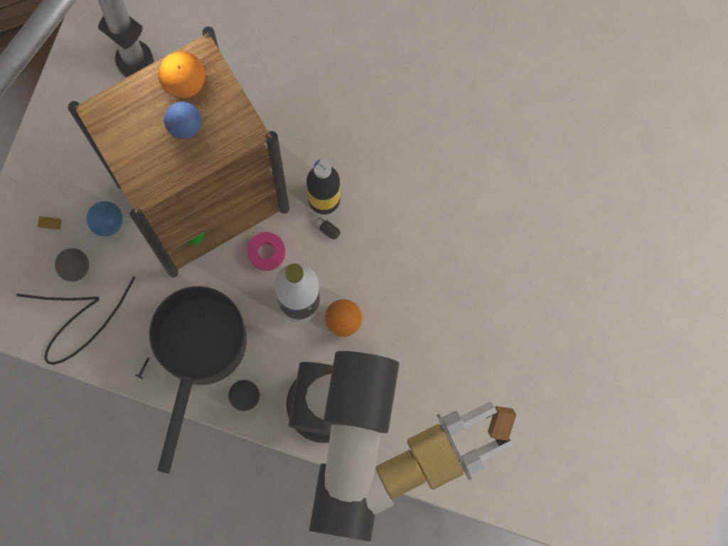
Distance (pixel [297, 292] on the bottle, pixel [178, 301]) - 1ft
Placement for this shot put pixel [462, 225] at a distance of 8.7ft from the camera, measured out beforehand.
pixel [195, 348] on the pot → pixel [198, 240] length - 0.6ft
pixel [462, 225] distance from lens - 8.7ft
